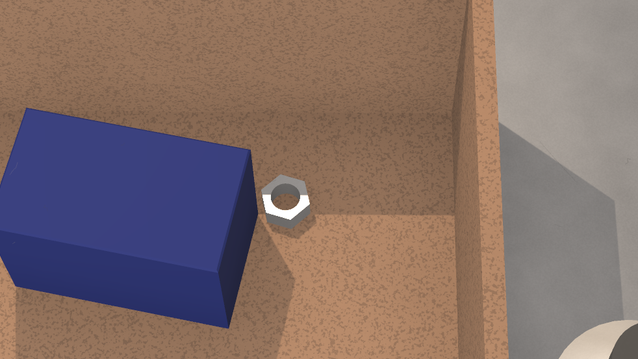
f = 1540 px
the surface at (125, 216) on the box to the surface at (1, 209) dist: 0.049 m
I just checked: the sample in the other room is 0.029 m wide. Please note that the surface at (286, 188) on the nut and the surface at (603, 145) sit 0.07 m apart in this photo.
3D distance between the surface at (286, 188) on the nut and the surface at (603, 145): 0.07 m
